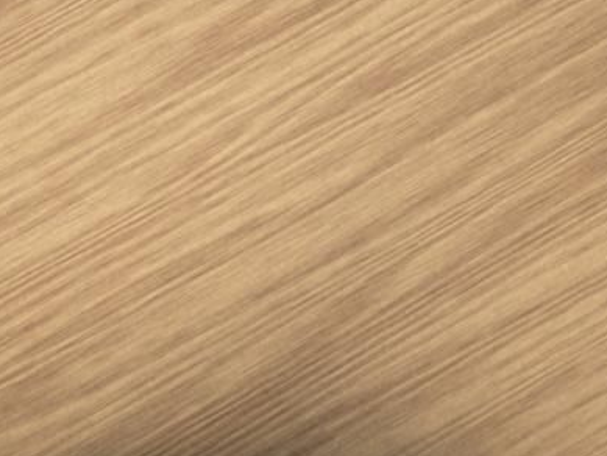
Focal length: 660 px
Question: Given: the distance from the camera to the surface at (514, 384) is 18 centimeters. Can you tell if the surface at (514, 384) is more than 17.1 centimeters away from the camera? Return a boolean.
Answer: True

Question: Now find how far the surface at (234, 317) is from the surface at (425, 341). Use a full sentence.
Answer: The distance from the surface at (425, 341) to the surface at (234, 317) is 5.1 centimeters.

